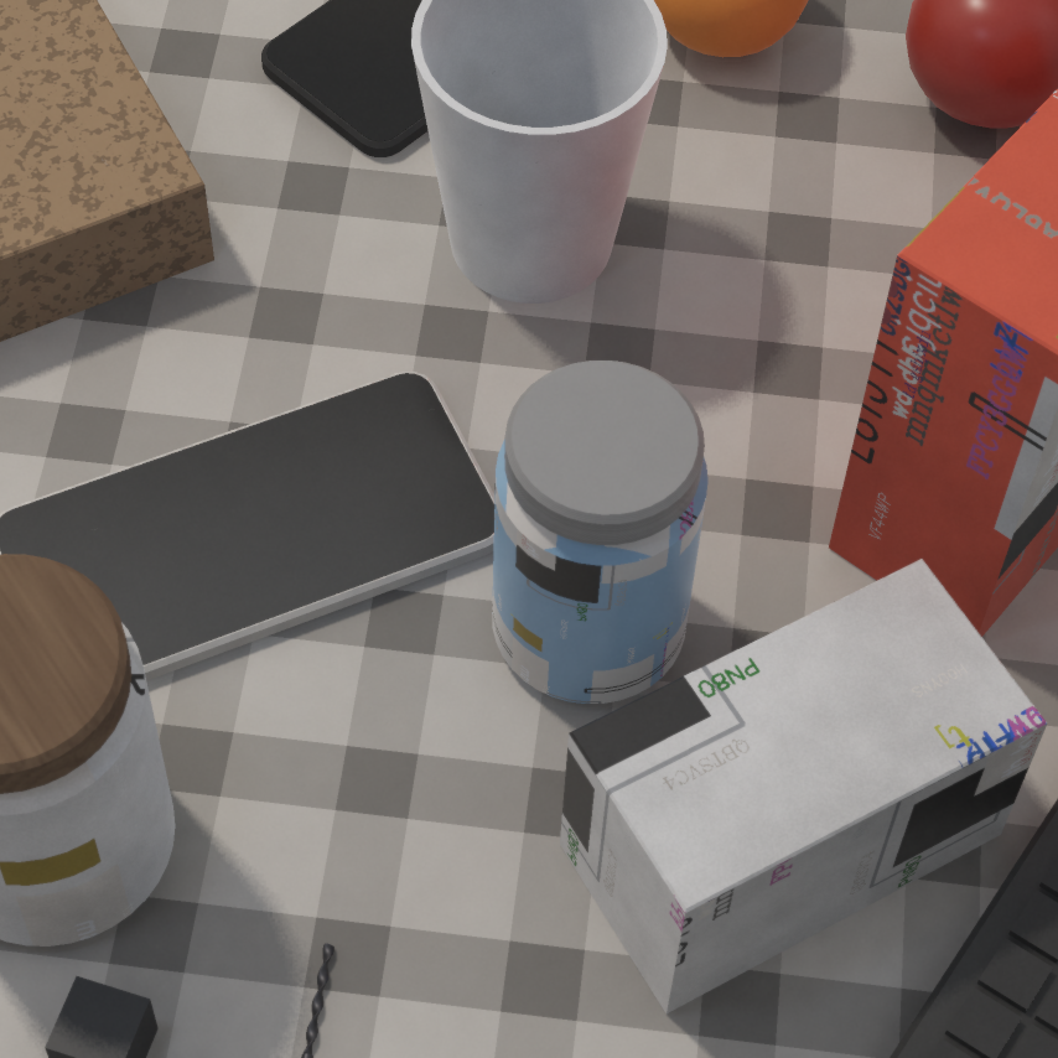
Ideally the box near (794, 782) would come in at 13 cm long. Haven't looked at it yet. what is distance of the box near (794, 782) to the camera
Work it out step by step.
Actual size ≈ 13.9 cm
Endpoints: (588, 889), (1003, 666)
Size in pixels = √((1003 − 588)² + (889 − 666)²) = 471 px
Focal length ≈ 2500 px
Distance from the camera = focal length × actual size / size in pixels = 2500 × 13.9 / 471 = 73.8 cm
